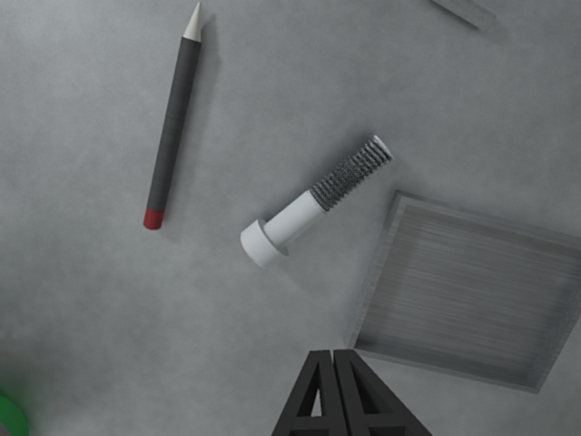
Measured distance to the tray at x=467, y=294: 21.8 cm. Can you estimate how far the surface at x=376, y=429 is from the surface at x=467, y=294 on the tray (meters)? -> I get 0.169 meters.
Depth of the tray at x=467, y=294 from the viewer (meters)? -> Depth: 0.218 meters.
